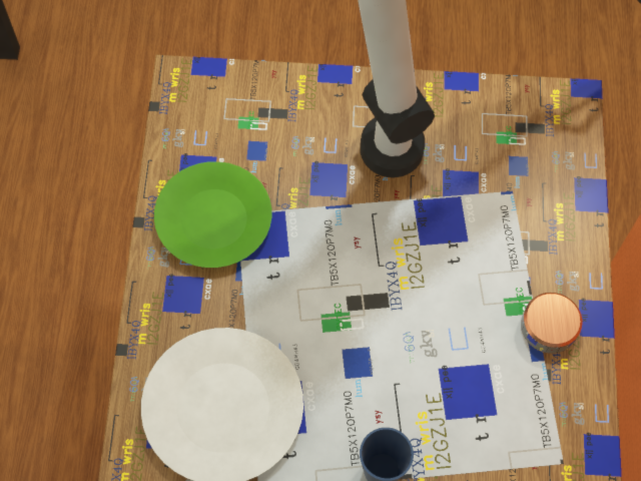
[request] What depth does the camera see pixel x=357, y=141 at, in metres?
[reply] ~1.86 metres
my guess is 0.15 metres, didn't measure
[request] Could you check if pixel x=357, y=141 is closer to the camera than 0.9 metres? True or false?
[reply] false
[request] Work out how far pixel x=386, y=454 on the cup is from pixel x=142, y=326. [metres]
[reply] ~0.4 metres
